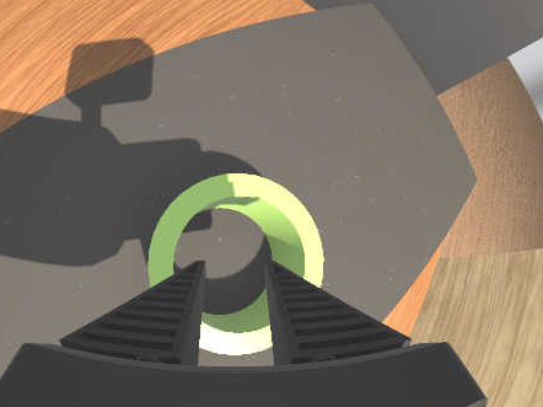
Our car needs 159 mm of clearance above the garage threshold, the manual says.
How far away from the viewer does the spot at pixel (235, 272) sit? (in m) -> 0.2m
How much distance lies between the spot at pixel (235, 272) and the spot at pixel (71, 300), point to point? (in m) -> 0.116m
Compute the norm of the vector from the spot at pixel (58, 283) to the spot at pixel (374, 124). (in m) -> 0.309m
